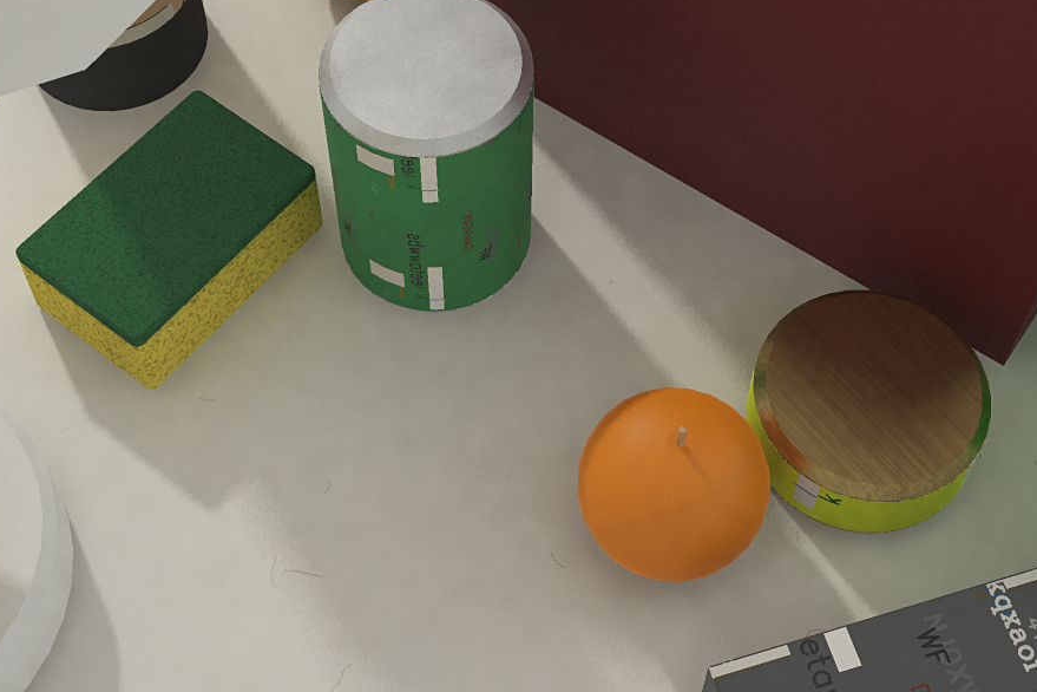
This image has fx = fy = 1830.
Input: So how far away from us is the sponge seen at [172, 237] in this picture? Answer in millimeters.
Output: The sponge seen at [172, 237] sits about 668 millimeters away.
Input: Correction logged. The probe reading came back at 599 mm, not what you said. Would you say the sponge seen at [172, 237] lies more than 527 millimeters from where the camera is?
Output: Yes.
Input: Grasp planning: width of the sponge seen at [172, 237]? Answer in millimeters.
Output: 64 millimeters wide.
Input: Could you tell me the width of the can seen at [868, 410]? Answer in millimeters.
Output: 75 millimeters
